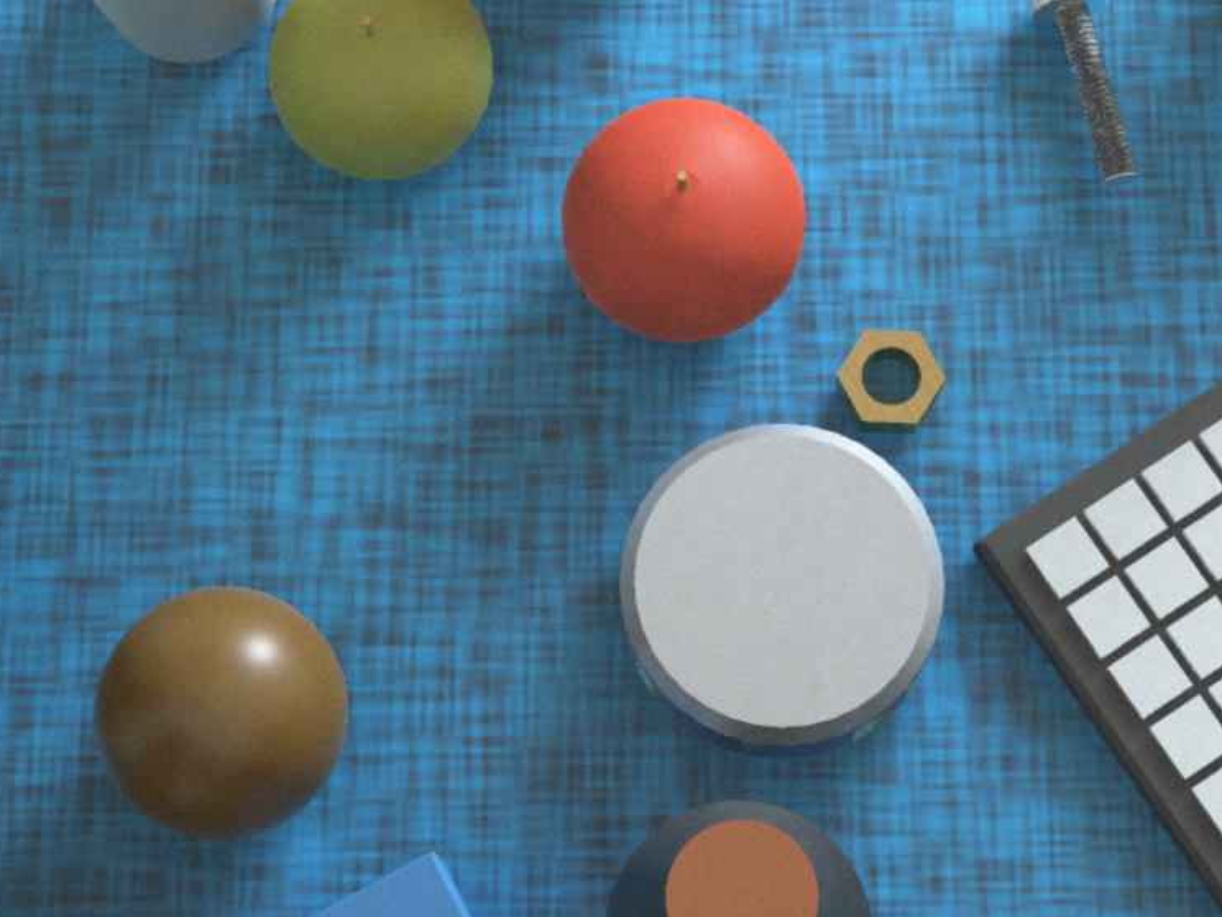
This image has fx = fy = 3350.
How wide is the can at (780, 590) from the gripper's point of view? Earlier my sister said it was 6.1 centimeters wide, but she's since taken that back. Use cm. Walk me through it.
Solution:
Distance ~ 87.2 cm
Edge pixels: (620, 591), (943, 591)
Span in pixels = 943 - 620 = 323 px
Actual span = distance * span in pixels / focal length = 87.2 * 323 / 3350 = 8.4 cm
